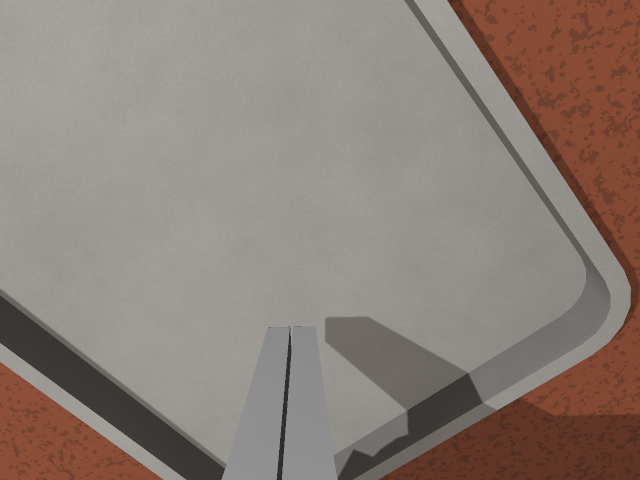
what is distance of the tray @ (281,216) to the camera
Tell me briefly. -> The depth of the tray @ (281,216) is 16.9 cm.
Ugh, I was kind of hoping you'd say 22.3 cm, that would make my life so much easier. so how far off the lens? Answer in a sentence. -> The z-distance from the camera to the tray @ (281,216) is 16.9 cm.
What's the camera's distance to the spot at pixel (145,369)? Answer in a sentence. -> Measured from the camera, the spot at pixel (145,369) is 19.4 cm away.
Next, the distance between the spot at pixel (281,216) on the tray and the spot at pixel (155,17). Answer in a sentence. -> In the real scene, the spot at pixel (281,216) on the tray and the spot at pixel (155,17) are separated by 6.6 cm, point to point.
